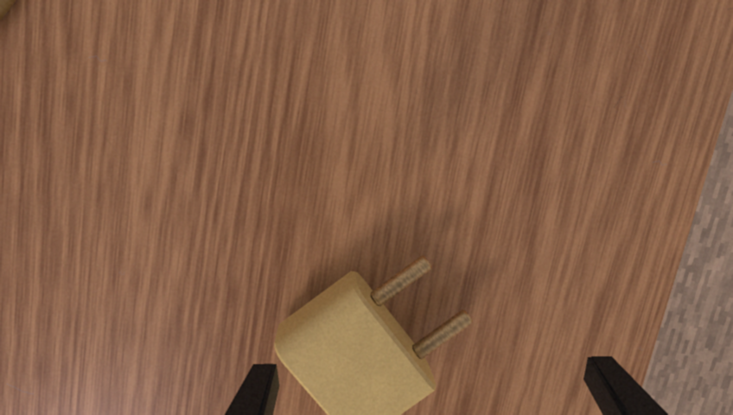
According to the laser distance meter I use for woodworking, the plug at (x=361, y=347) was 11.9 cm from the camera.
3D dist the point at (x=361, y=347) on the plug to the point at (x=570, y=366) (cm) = 6.8
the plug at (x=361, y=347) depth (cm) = 11.9
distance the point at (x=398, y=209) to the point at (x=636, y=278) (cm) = 7.3
